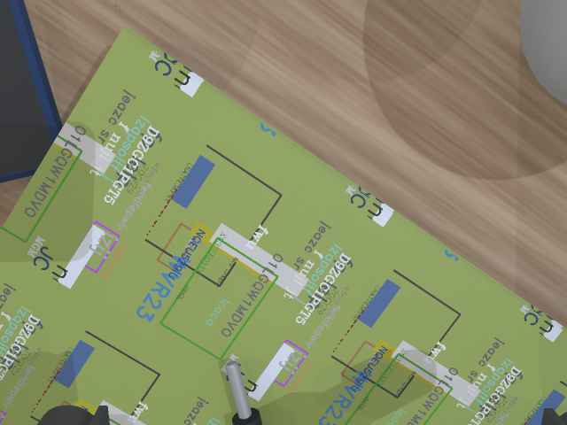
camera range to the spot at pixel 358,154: 0.163 m
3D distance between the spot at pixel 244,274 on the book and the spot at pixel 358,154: 0.056 m
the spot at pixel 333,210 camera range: 0.143 m
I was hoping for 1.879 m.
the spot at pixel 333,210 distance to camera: 0.143 m
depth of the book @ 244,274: 0.145 m
